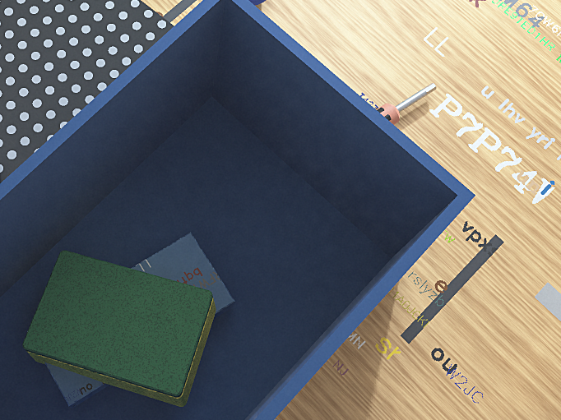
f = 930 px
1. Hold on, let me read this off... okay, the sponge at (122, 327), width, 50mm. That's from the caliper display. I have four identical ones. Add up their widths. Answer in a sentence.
That would be 200mm.
